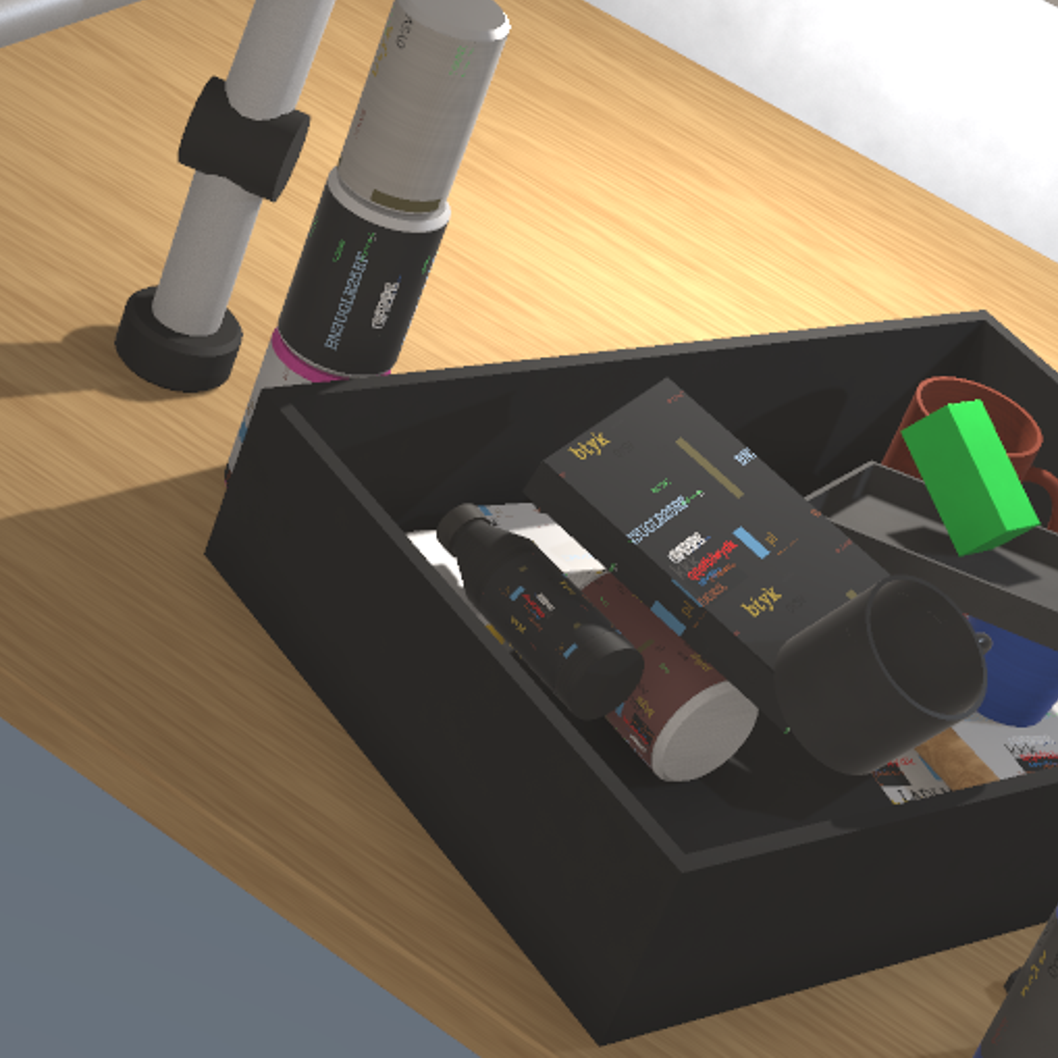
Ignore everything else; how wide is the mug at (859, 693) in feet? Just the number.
0.4
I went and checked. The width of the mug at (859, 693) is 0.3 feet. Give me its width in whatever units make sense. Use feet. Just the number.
0.3
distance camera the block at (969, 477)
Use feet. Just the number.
5
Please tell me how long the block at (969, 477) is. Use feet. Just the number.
0.2
